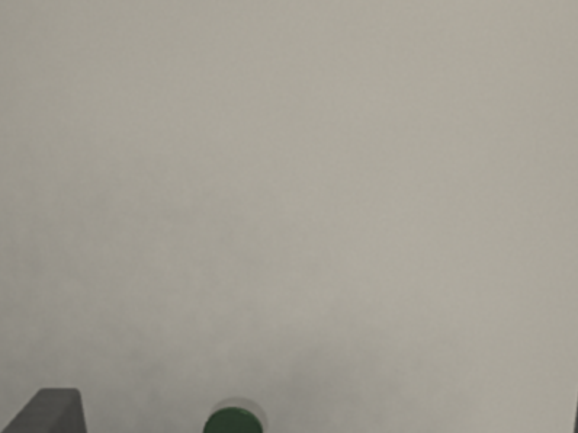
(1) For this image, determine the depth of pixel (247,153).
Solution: About 16 centimetres.
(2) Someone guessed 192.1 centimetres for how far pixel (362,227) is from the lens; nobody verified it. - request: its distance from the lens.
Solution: About 16.2 centimetres.
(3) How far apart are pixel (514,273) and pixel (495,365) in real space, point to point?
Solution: About 3 centimetres.
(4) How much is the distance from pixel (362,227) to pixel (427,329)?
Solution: About 3.7 centimetres.
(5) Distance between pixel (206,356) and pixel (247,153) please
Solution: About 6.3 centimetres.
